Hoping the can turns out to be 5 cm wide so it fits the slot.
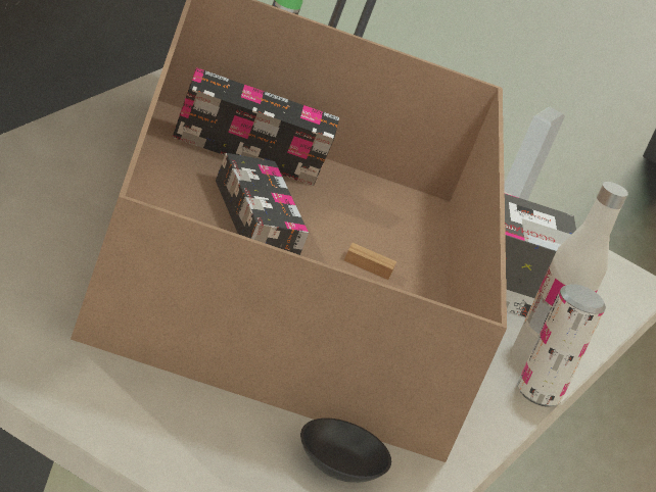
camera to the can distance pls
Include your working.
Real size ≈ 5.1 cm
Edge pixels: (539, 335), (582, 355)
Size in pixels = √((582 − 539)² + (355 − 335)²) = 47 px
Focal length ≈ 2100 px
Distance from the camera = focal length × real size / size in pixels = 2100 × 5.1 / 47 = 227.9 cm
